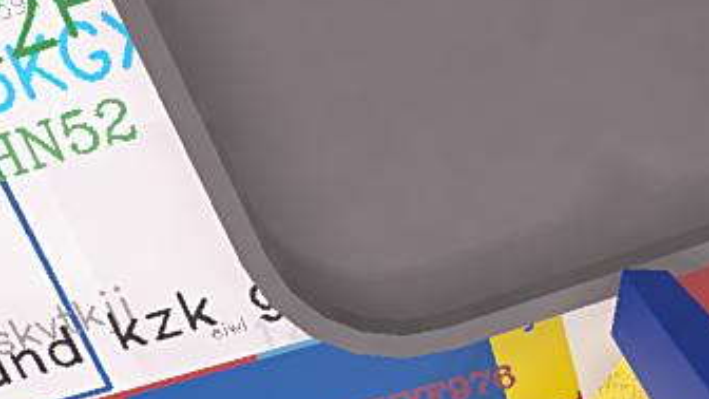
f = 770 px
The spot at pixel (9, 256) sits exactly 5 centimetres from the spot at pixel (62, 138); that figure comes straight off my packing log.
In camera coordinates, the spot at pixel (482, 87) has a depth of 24.4 centimetres.
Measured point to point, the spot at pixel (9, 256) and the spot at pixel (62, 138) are 5 centimetres apart.
